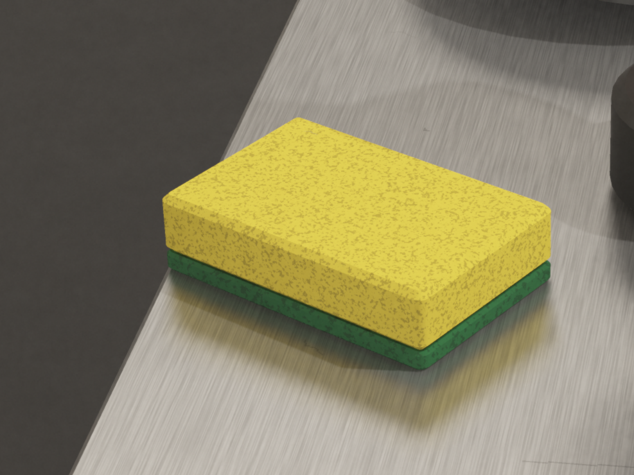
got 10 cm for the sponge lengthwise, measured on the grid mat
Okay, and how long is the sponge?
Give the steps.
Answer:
Actual size ≈ 10.0 cm (as stated)
Answer: 10.0 cm
